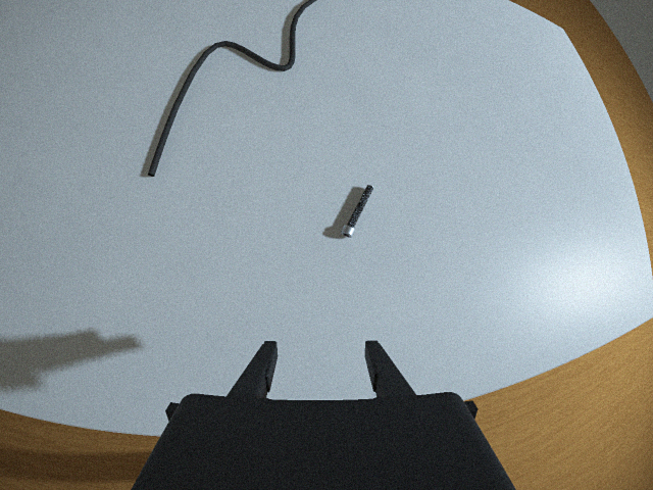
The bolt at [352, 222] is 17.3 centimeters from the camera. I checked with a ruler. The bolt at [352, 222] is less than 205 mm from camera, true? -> Yes
